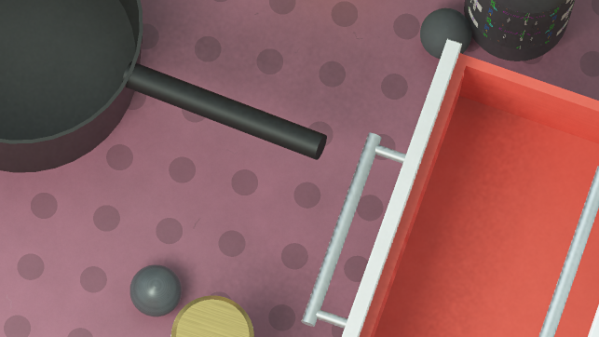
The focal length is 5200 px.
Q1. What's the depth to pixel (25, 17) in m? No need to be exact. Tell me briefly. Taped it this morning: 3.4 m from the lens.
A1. The range from the camera to pixel (25, 17) is 3.4 m.

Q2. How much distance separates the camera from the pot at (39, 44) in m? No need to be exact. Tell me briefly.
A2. The distance from the camera to the pot at (39, 44) is 3.4 m.

